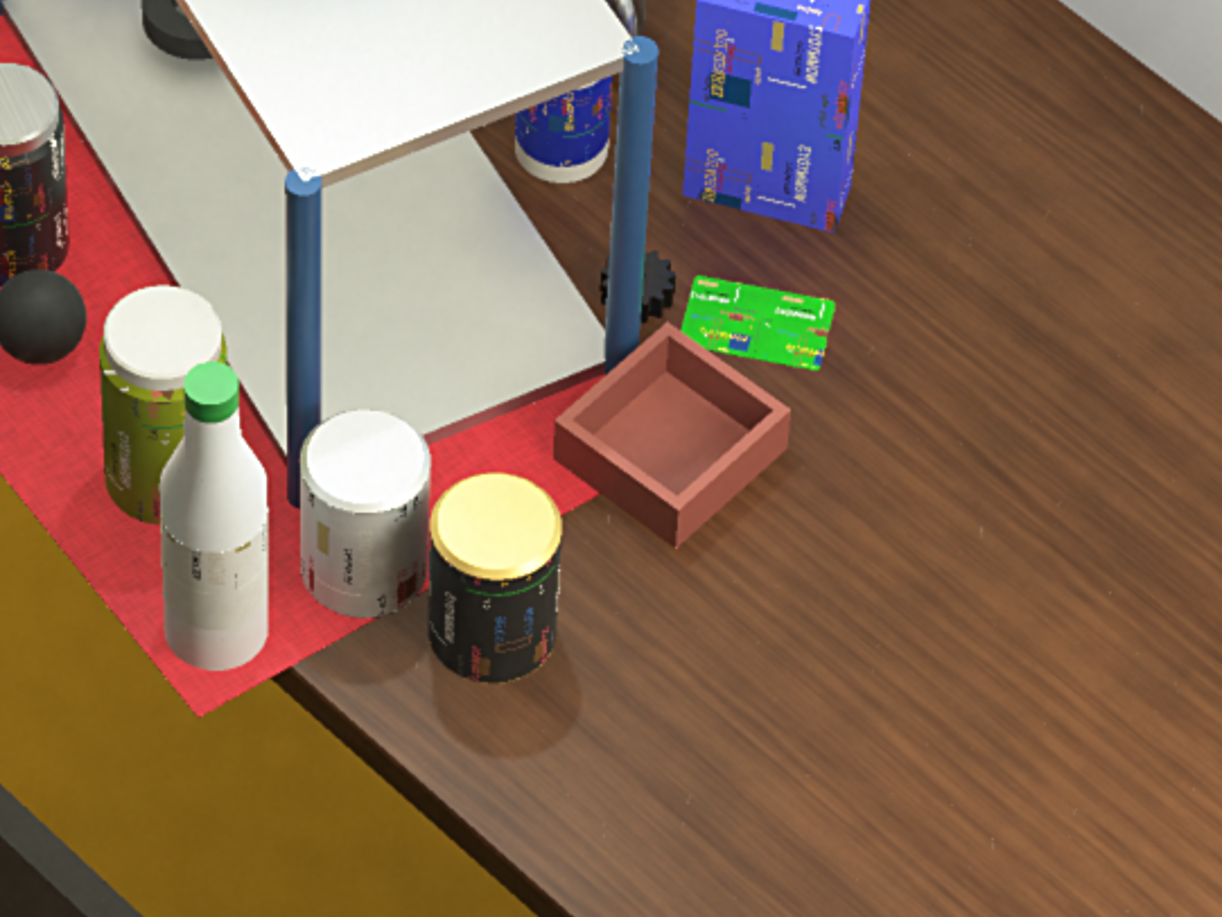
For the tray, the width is 11 centimeters.
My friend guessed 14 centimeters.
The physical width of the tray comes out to 11 centimeters.
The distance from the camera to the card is 374 centimeters.
